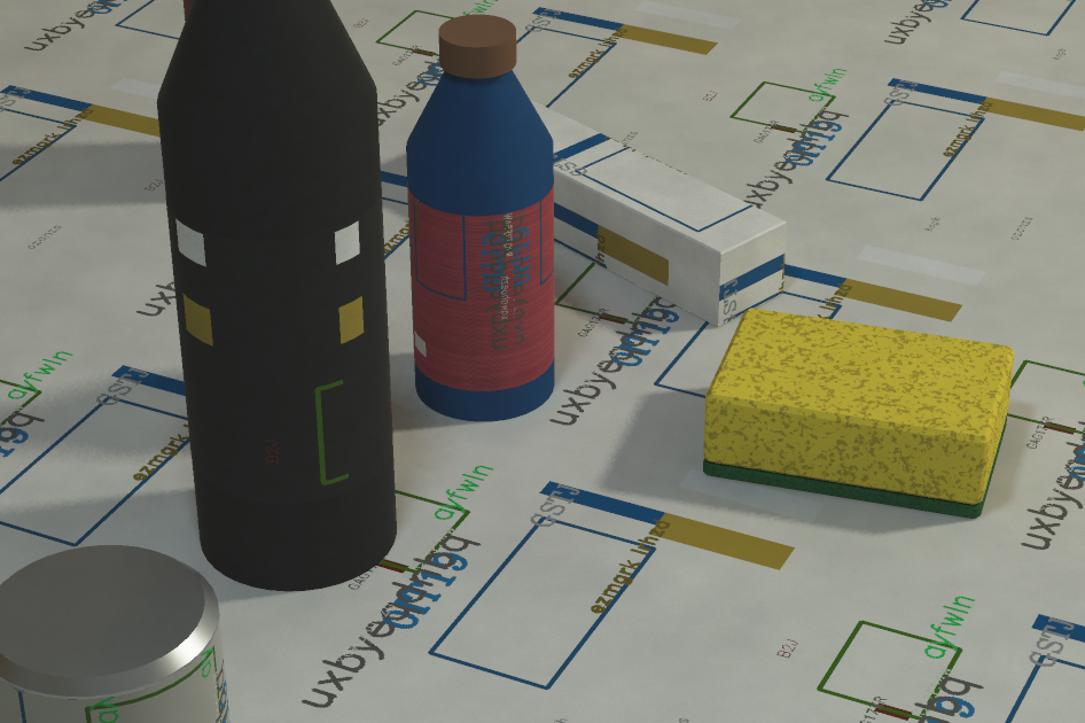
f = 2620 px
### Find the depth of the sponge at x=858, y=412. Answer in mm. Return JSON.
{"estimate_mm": 1015}

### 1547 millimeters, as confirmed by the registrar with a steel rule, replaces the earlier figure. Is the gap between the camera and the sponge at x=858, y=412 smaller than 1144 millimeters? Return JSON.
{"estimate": false}

